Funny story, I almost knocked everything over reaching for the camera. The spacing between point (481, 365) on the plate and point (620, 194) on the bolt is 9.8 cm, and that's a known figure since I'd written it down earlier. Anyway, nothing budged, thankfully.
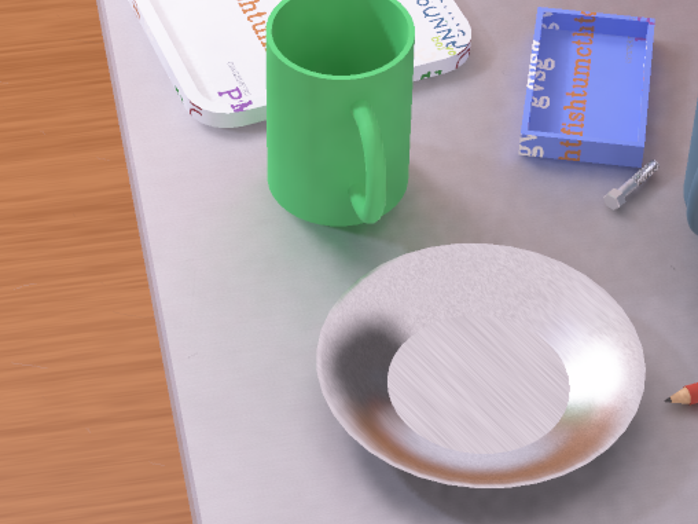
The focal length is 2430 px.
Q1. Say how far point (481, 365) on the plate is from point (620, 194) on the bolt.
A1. 9.8 cm.

